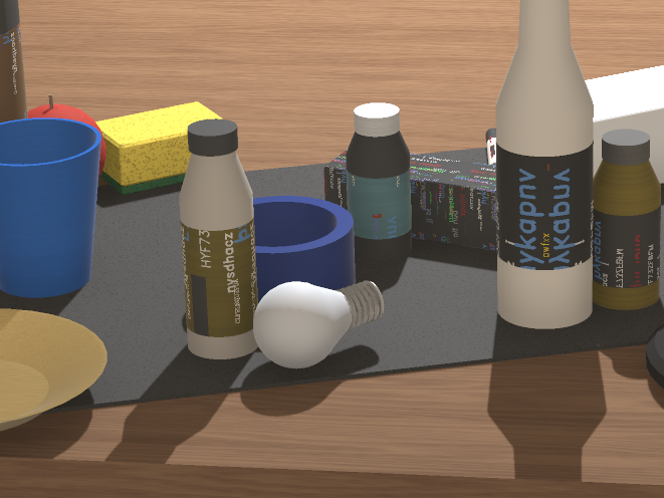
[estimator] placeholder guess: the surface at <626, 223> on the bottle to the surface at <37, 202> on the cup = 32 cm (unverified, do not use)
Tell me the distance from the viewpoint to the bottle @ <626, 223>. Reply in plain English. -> Roughly 161 cm.
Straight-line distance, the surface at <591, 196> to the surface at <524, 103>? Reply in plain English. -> ~8 cm
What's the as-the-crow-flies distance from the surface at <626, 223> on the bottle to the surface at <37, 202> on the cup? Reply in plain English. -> It's about 37 cm.
